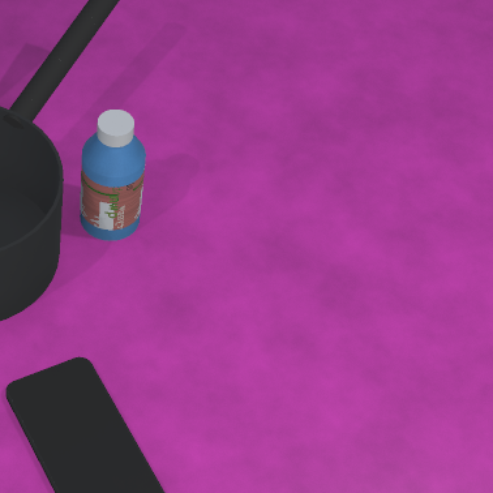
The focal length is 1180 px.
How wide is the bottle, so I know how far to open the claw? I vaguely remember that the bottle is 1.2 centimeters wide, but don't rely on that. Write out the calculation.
Depth ≈ 98.2 cm
Edges: (81, 172), (142, 178)
Size in pixels = √((142 − 81)² + (178 − 172)²) = 61 px
Actual size = depth × size in pixels ÷ focal length = 98.2 × 61 ÷ 1180 = 5.1 cm
